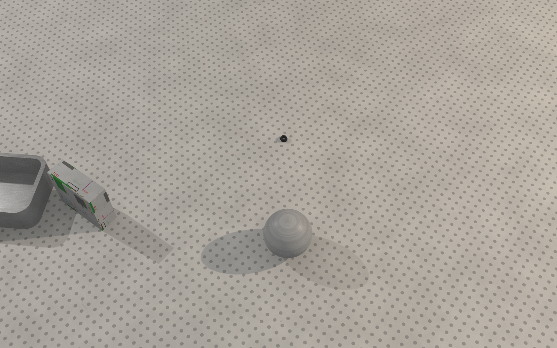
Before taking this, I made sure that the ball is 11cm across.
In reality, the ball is 11cm wide.
